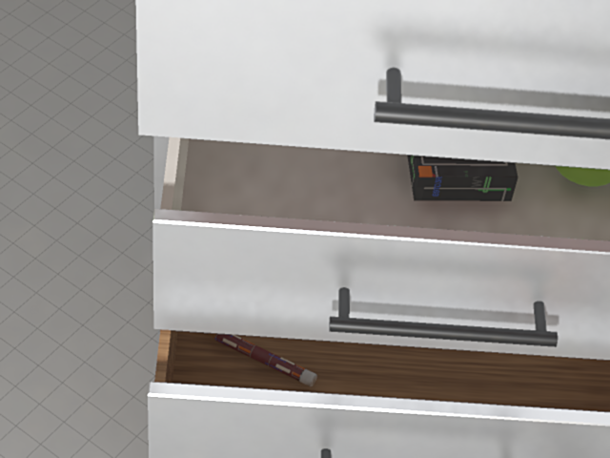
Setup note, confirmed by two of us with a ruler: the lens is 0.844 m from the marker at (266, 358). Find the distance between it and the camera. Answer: 0.844 m
